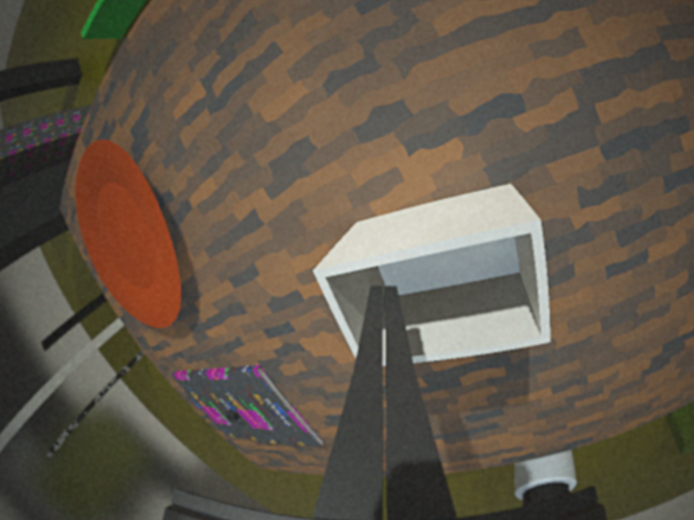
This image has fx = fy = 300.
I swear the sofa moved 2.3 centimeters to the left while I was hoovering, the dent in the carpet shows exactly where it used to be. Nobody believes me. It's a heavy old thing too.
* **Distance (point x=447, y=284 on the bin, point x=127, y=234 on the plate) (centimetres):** 35.6
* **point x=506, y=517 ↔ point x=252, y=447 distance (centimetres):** 53.5
